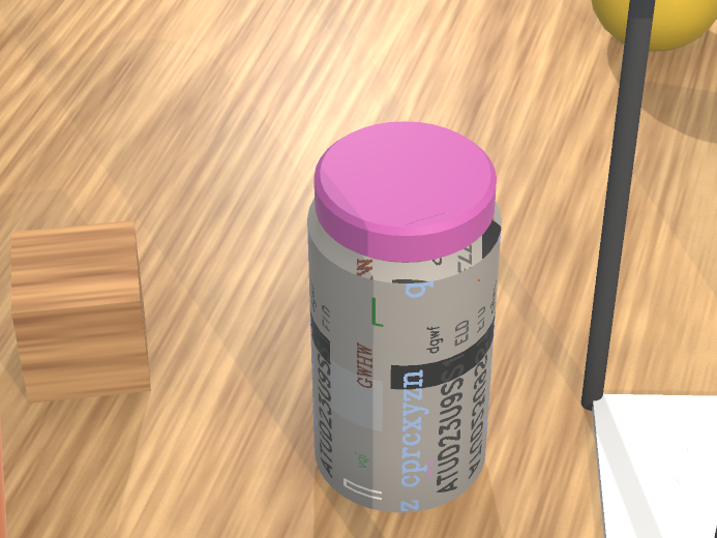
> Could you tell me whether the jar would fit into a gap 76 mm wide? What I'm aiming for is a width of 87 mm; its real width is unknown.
Yes
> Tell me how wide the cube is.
49 mm
